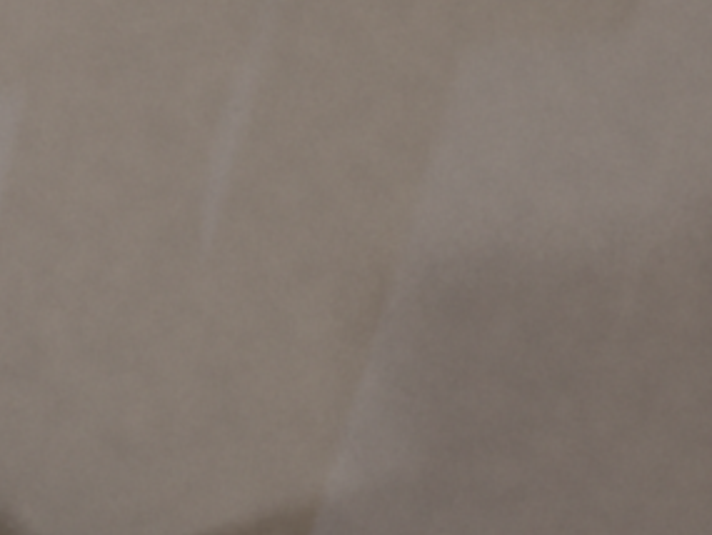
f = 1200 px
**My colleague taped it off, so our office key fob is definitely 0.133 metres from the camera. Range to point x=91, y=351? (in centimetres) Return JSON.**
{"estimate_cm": 10.3}

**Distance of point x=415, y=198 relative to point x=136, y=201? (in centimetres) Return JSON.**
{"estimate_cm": 2.5}

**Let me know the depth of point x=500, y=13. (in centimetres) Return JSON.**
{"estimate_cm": 10.7}

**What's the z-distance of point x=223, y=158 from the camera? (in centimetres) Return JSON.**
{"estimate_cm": 10.3}

